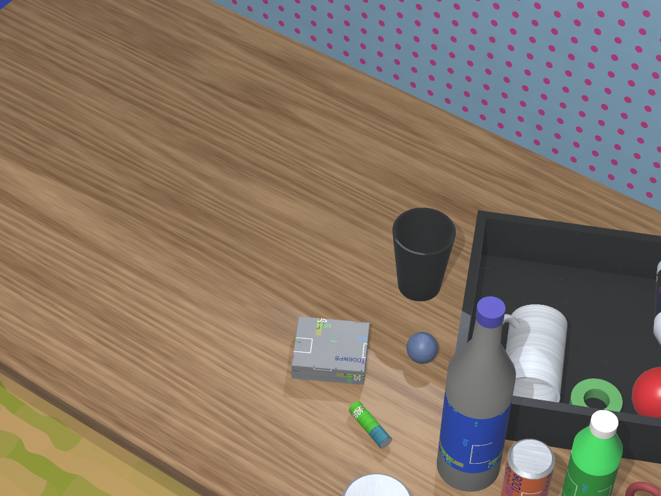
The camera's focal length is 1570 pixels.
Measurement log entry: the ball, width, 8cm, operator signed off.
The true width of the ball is 8cm.
